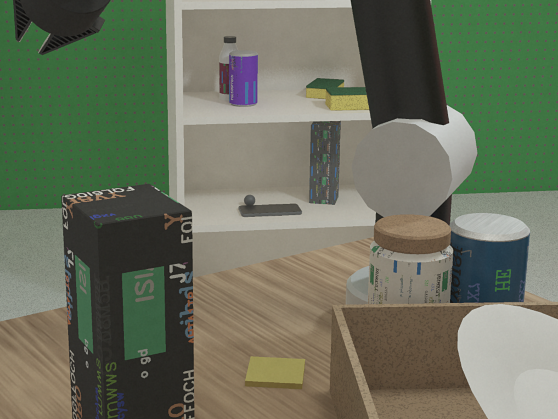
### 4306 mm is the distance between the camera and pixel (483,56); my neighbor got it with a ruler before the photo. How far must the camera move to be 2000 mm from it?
2306 mm

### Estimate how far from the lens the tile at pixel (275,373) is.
1087 mm

